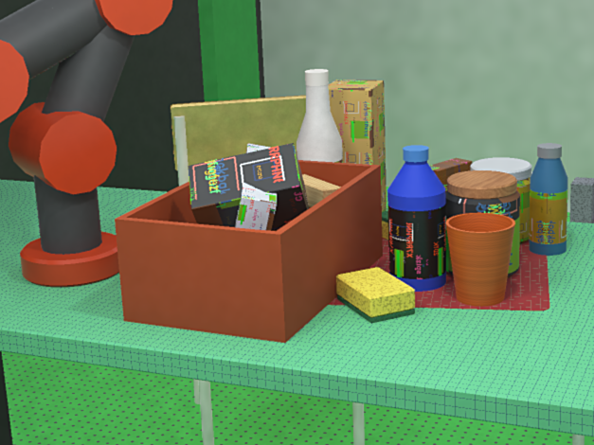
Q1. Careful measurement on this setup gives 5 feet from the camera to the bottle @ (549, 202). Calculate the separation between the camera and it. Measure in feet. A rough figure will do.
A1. 5 feet

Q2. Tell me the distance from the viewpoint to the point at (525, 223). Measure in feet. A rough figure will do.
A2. about 5 feet

